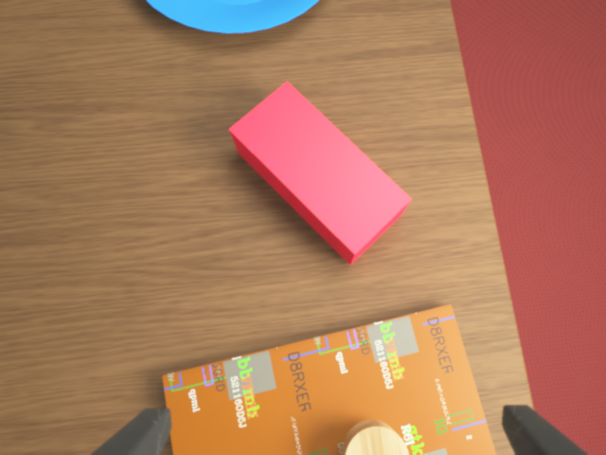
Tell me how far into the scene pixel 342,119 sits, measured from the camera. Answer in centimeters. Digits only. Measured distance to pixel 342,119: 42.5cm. 42.5
